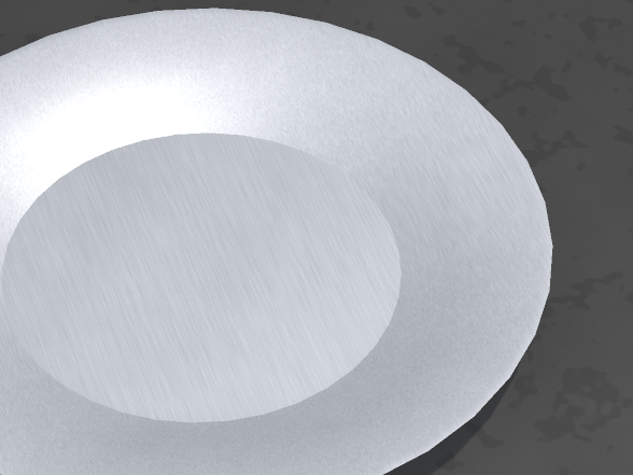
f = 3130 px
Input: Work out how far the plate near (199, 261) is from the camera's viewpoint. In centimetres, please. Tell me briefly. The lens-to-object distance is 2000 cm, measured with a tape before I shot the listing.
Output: That 2000 cm doesn't fit this picture. I'd estimate 103.8 cm.
